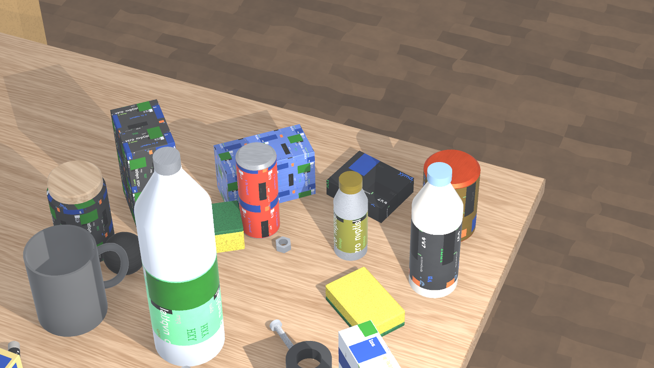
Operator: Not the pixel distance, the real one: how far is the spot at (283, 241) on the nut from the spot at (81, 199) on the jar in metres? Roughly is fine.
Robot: 0.3m
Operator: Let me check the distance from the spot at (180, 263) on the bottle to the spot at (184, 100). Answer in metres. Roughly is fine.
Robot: 0.5m
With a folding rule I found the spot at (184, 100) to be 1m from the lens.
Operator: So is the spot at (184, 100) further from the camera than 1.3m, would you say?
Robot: No
